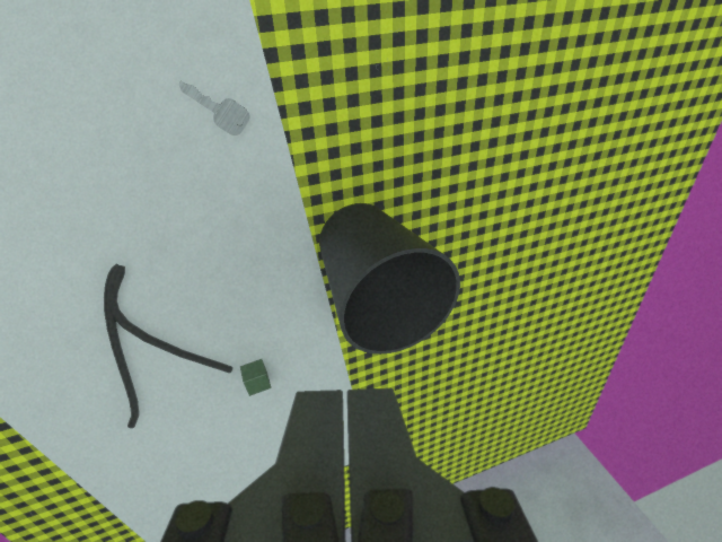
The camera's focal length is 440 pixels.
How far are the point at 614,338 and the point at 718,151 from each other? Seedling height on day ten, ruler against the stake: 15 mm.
1740 mm.
